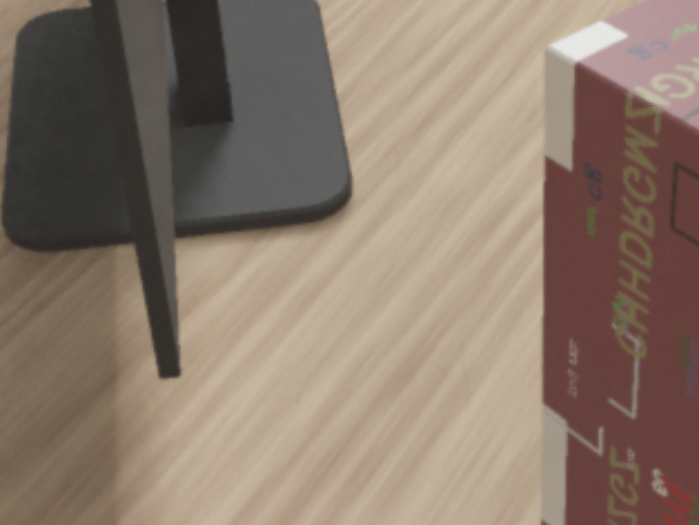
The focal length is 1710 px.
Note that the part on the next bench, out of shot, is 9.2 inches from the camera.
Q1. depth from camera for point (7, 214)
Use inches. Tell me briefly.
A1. 32.6 inches from the camera.

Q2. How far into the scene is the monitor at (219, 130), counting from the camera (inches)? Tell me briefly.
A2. Around 34.4 inches.

